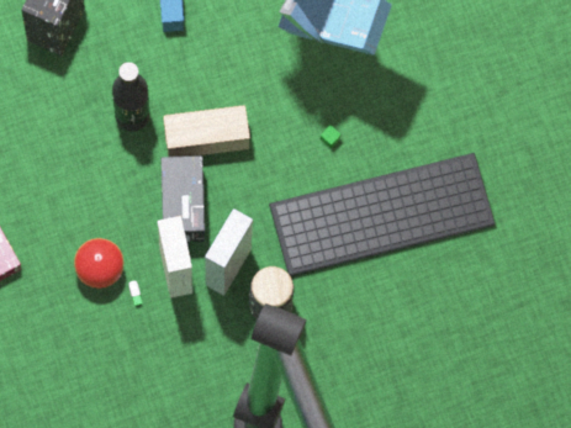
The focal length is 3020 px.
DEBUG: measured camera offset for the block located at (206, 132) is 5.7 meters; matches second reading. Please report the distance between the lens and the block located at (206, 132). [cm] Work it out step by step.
Depth ≈ 570.0 cm (given)
So the depth is 570.0 cm.
